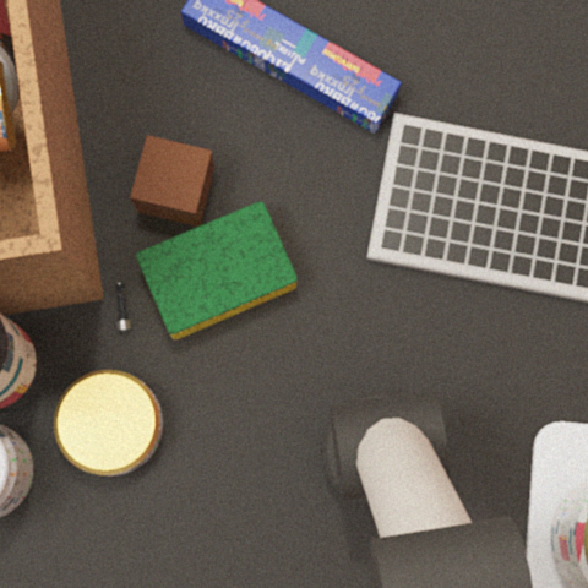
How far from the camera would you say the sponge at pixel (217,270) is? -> 1105 mm.
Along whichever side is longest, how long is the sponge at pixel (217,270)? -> 114 mm.
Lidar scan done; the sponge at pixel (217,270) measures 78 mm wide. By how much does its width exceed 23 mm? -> 55 mm.
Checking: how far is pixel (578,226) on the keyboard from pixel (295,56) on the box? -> 285 mm.
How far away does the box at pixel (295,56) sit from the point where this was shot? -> 1149 mm.
